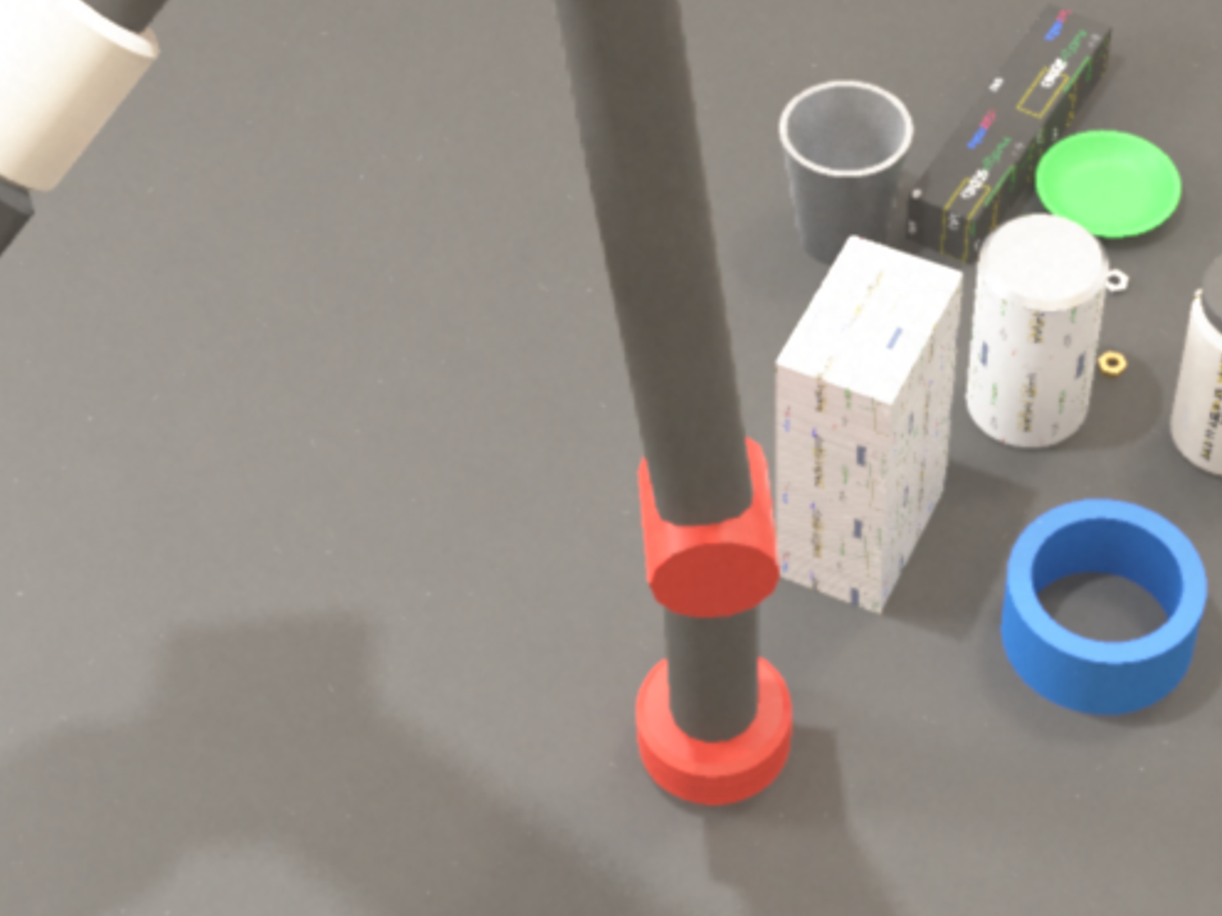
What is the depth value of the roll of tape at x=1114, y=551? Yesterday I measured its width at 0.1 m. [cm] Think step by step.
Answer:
Real size ≈ 10.0 cm (your figure)
Endpoints: (1006, 588), (1197, 626)
Size in the image = √((1197 − 1006)² + (626 − 588)²) = 195 px
Focal length ≈ 2640 px
Depth = focal length × real size / size in the image = 2640 × 10.0 / 195 = 135.4 cm
